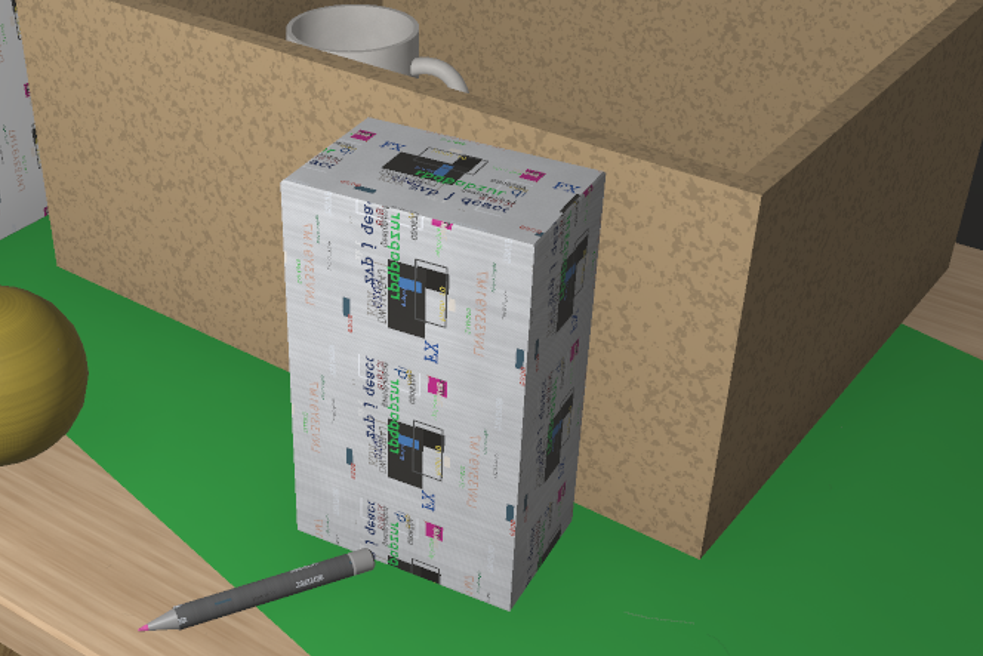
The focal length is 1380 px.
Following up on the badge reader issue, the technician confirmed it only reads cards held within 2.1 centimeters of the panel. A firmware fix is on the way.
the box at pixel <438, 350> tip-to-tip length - 17.8 centimeters
